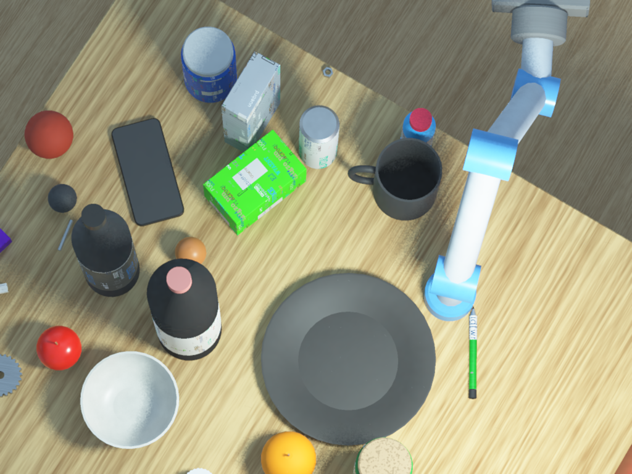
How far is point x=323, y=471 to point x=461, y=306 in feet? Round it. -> 1 foot
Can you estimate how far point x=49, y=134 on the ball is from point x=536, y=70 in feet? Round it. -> 2 feet
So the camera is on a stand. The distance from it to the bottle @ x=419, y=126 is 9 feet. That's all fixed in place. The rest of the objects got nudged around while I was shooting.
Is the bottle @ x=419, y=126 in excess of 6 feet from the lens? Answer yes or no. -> yes
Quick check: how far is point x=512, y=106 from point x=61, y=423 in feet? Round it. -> 2 feet
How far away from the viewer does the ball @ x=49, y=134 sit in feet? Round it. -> 9 feet
